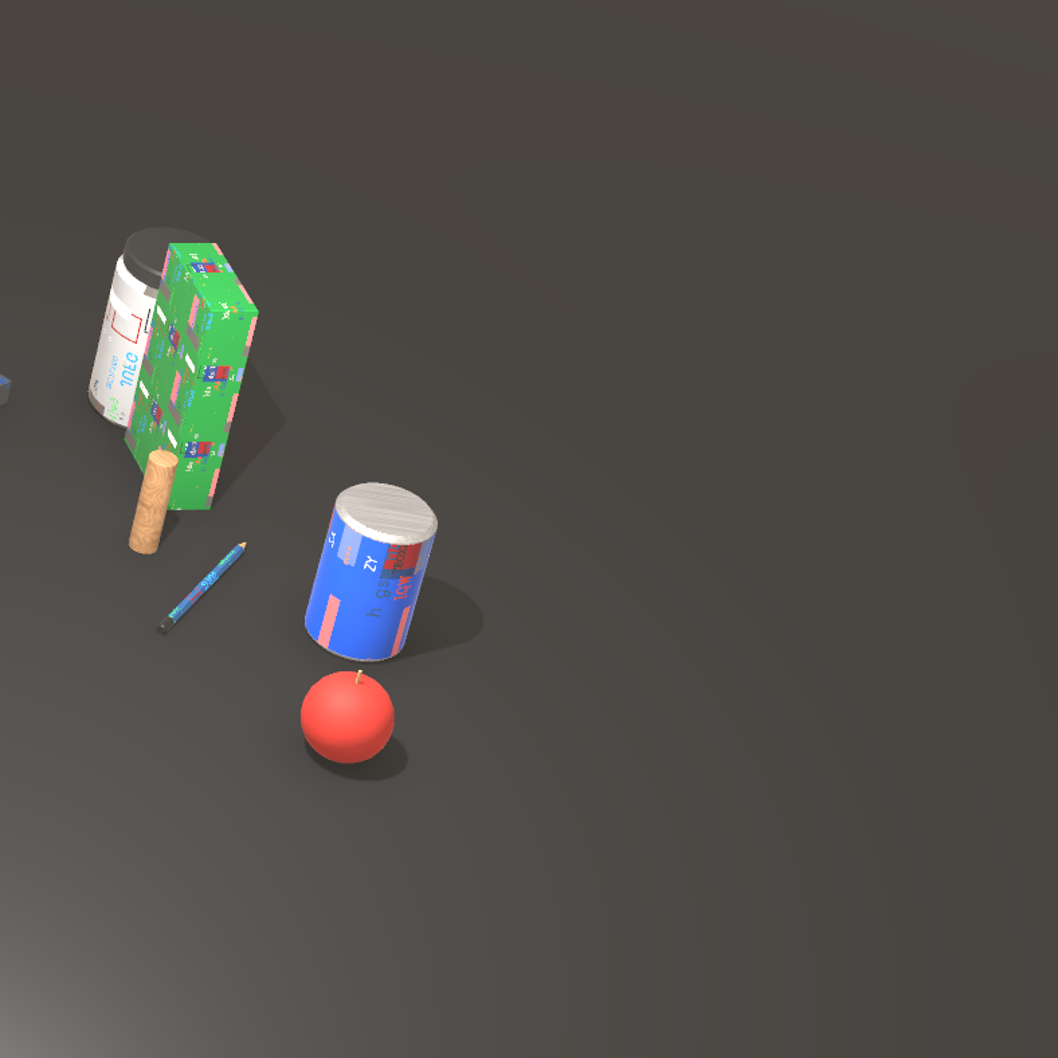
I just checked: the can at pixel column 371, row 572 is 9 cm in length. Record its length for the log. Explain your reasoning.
True span ≈ 9.0 cm (your figure)
Answer: 9.0 cm
